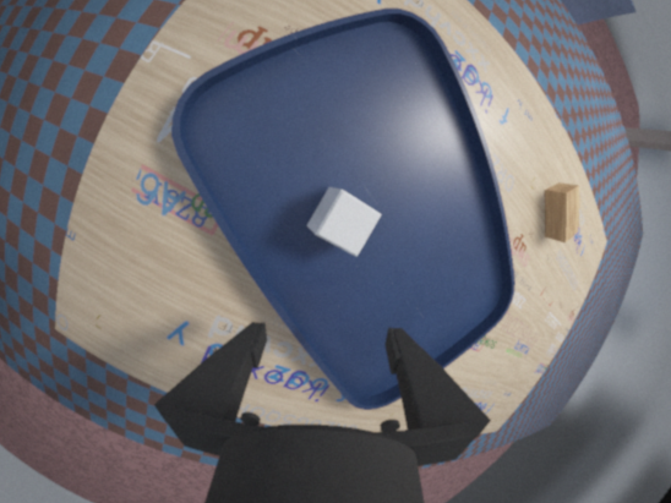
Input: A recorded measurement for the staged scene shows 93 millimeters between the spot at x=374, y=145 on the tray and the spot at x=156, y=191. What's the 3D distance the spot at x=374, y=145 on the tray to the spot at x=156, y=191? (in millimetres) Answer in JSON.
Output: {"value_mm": 93}
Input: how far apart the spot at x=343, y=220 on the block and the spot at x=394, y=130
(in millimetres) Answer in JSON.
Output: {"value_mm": 50}
